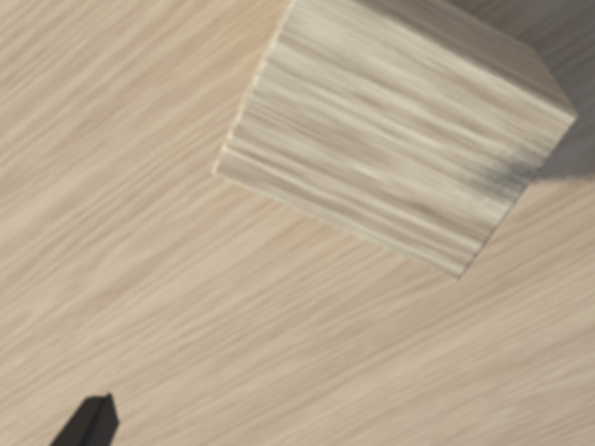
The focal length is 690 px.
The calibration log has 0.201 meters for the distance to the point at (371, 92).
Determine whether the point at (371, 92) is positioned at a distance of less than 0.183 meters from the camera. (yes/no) no
